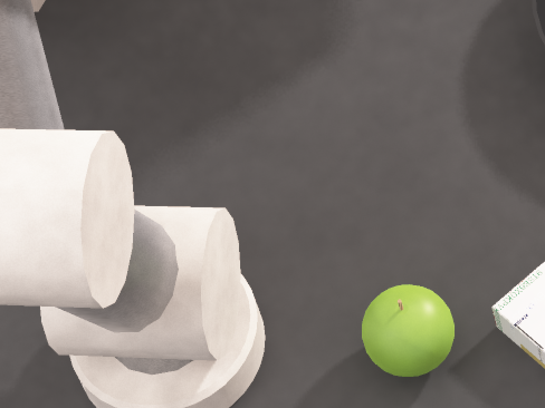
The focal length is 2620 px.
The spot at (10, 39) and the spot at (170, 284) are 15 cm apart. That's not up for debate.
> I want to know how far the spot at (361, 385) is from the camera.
143 cm
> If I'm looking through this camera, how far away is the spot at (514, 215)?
148 cm
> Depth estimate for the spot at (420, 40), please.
156 cm
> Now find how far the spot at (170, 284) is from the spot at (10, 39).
15 cm
